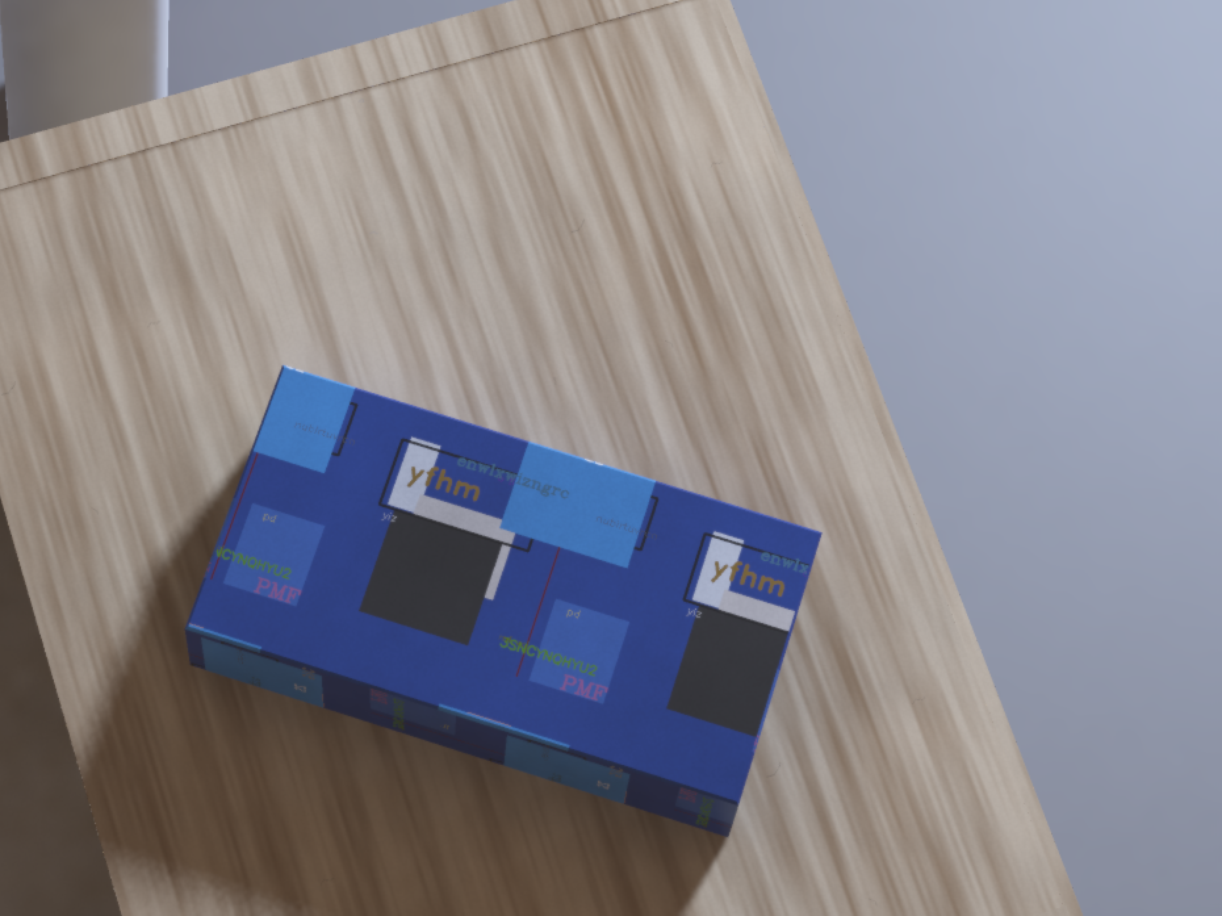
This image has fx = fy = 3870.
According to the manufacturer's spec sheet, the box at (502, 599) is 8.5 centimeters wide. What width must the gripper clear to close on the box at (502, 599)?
8.5 centimeters
